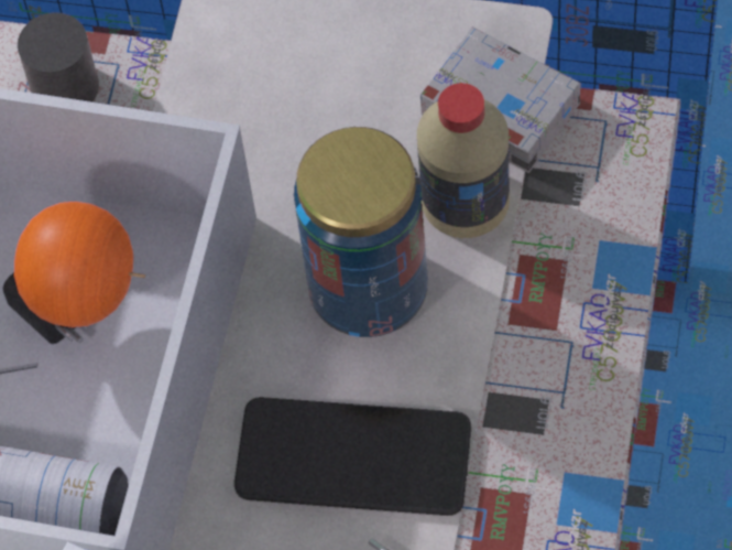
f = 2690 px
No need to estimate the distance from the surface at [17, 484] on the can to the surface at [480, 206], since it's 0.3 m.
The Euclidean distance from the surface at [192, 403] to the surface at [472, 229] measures 0.2 m.
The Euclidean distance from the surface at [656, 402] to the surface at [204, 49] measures 0.8 m.
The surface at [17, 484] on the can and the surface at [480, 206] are 0.3 m apart.
